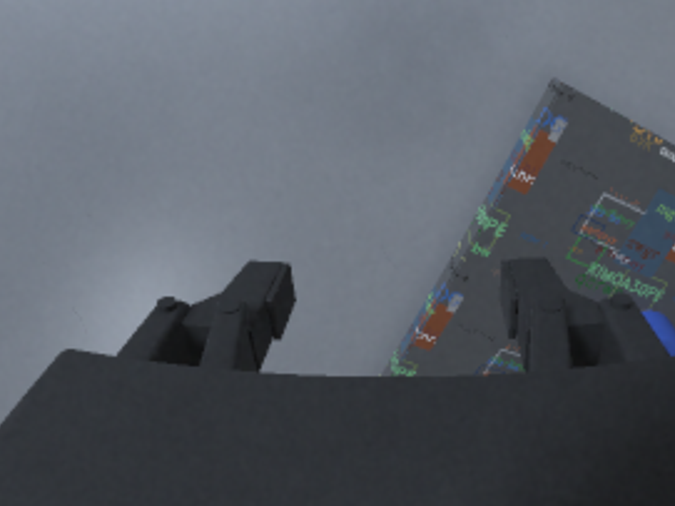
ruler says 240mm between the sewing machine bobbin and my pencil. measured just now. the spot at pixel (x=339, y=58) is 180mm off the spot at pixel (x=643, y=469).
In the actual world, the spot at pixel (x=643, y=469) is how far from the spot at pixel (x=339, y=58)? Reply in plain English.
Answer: 180mm
